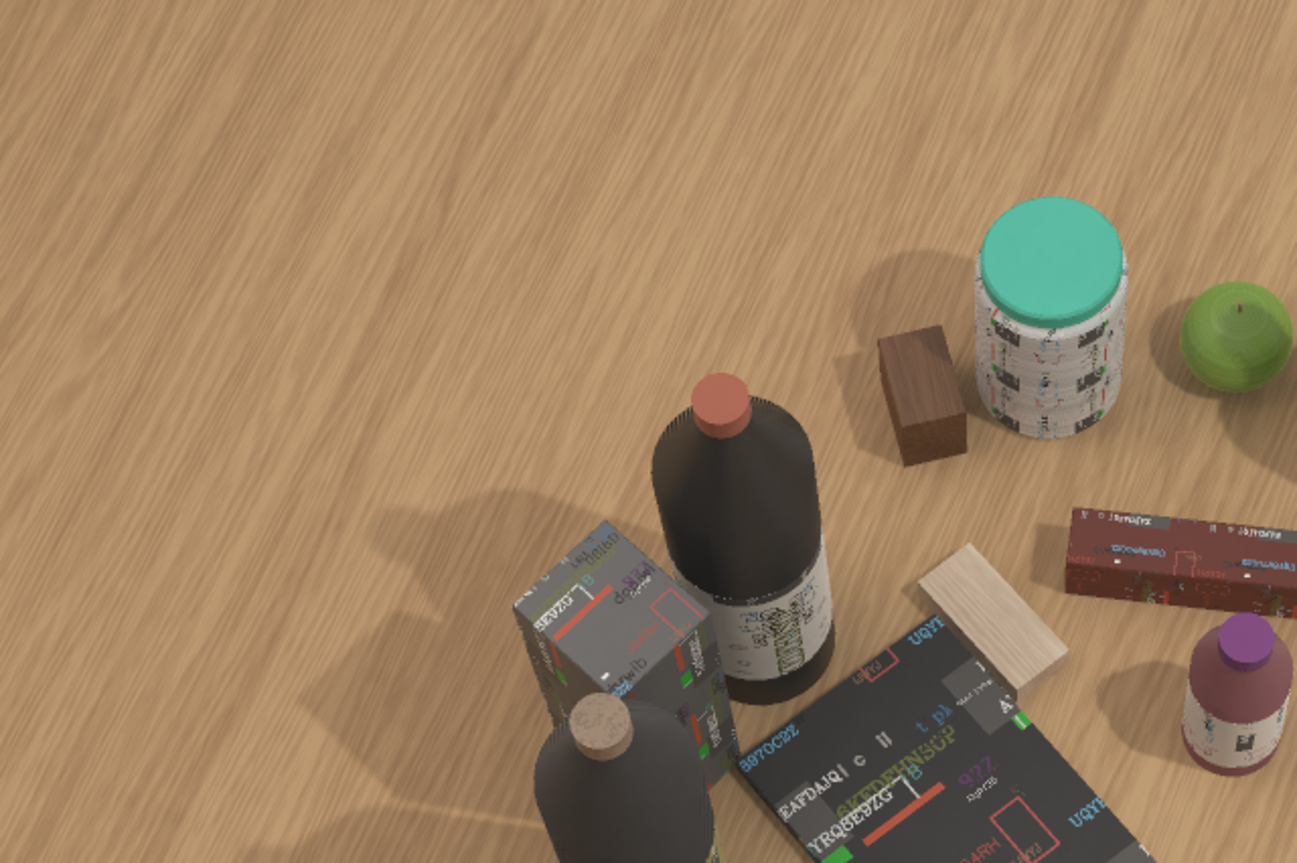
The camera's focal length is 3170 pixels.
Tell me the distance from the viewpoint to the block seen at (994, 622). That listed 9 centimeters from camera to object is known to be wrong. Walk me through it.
Real size ≈ 9.4 cm
Endpoints: (941, 565), (1045, 679)
Apparent size = √((1045 − 941)² + (679 − 565)²) = 154 px
Depth = focal length × real size / apparent size = 3170 × 9.4 / 154 = 193.5 cm
